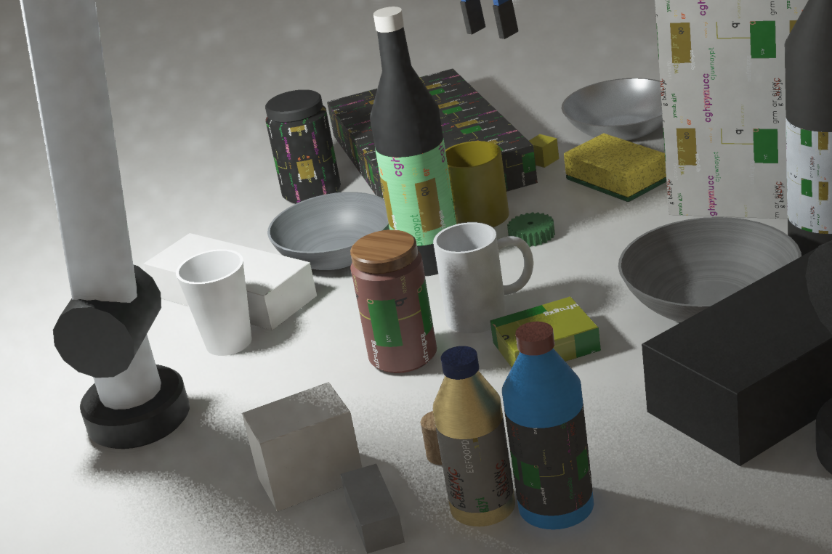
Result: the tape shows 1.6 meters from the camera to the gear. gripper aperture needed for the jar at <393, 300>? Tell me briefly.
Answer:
The jar at <393, 300> measures 0.07 meters across.
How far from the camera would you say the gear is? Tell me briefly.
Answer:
The camera depth at the gear is 1.6 meters.
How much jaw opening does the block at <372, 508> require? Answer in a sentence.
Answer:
The width across the block at <372, 508> works out to 0.036 meters.
